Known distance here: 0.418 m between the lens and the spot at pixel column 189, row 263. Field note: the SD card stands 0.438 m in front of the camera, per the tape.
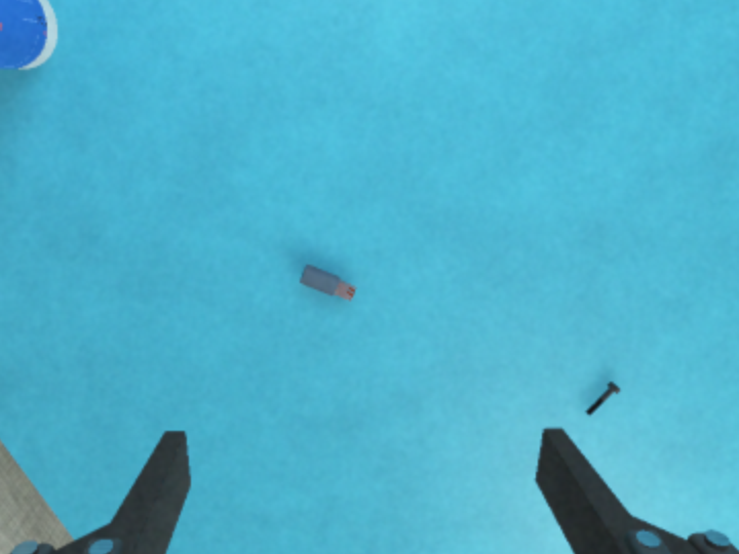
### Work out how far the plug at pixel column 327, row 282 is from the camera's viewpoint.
around 0.417 m

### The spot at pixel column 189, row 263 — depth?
0.418 m

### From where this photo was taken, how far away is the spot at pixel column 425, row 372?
around 0.466 m

